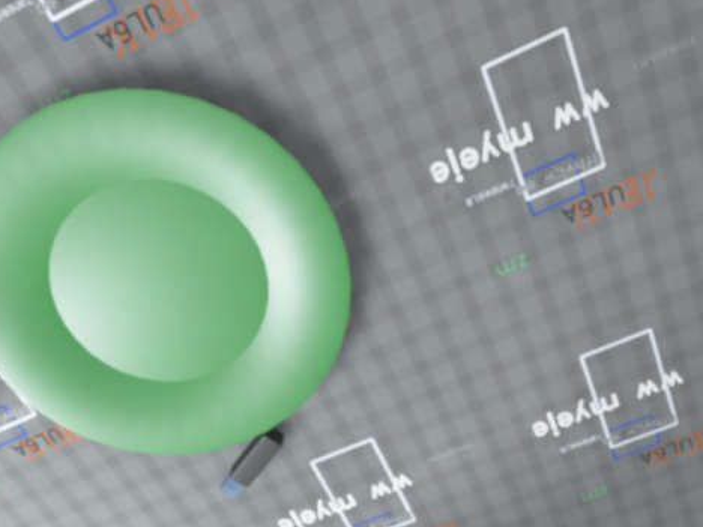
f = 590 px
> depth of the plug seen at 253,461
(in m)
Roughly 0.374 meters.
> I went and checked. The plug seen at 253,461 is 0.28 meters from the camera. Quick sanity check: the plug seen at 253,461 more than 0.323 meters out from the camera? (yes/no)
No.
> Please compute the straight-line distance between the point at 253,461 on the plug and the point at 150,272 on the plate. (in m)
Roughly 0.104 meters.
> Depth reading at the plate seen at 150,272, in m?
Roughly 0.253 meters.
